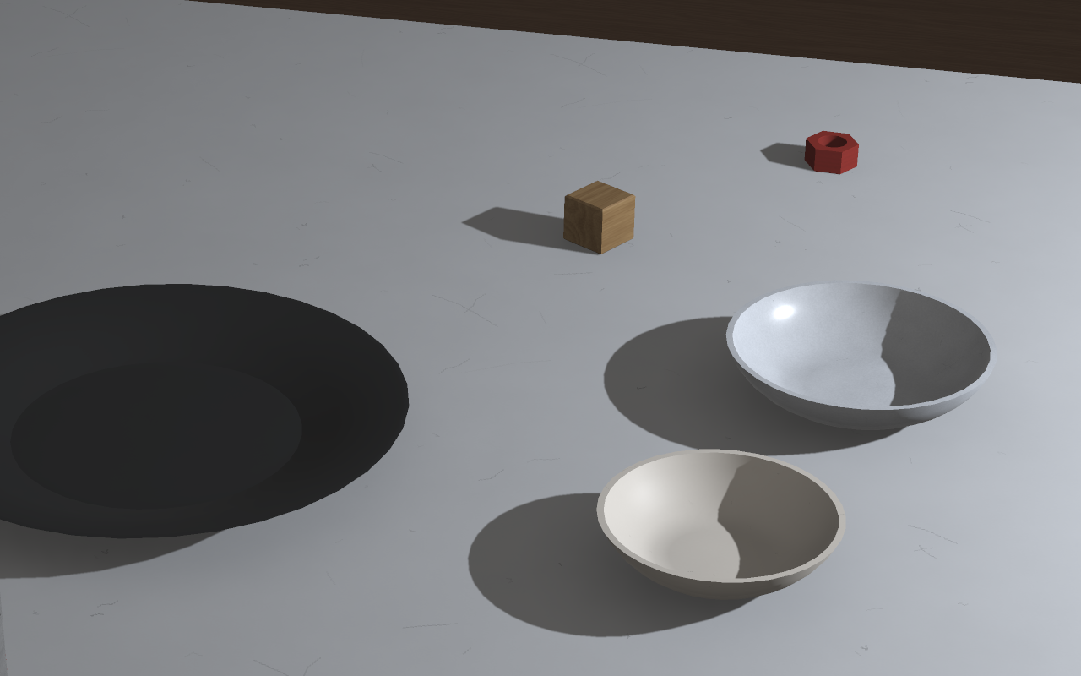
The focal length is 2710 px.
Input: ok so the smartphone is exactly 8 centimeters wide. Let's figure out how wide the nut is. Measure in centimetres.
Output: 2.9 centimeters
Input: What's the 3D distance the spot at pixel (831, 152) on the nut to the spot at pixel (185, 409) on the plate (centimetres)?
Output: 42.8 centimeters
